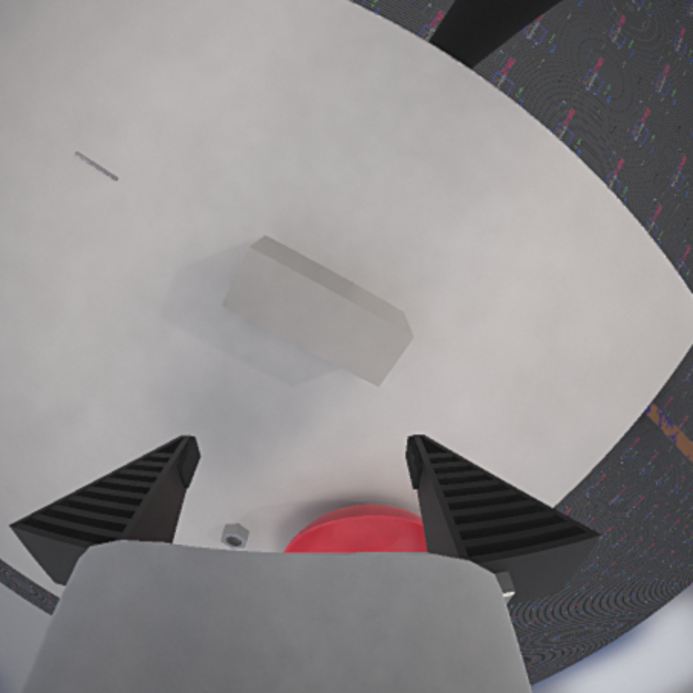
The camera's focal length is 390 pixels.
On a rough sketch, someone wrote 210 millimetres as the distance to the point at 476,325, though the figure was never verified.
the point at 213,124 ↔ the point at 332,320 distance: 144 millimetres
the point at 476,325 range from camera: 258 millimetres
